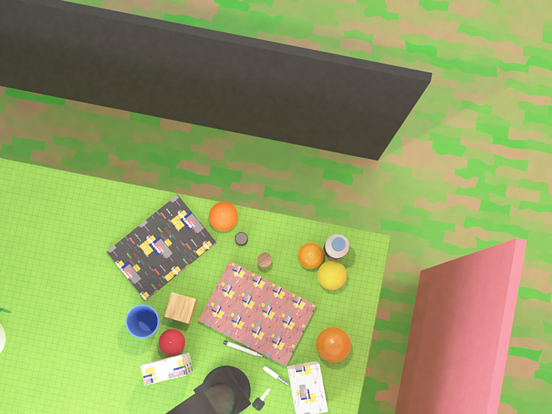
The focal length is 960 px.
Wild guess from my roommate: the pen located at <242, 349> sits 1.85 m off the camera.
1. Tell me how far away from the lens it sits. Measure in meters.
The pen located at <242, 349> is at a depth of 2.19 m.
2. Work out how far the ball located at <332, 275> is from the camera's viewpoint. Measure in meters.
The range from the camera to the ball located at <332, 275> is 2.15 m.
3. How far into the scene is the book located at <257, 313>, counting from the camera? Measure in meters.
The camera depth at the book located at <257, 313> is 2.19 m.
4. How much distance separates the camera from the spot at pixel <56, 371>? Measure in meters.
The depth of the spot at pixel <56, 371> is 2.19 m.
